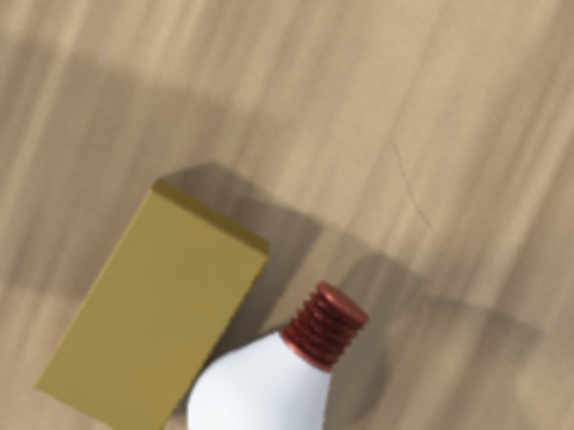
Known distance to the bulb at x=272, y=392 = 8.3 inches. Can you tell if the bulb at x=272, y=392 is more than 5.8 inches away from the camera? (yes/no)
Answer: yes
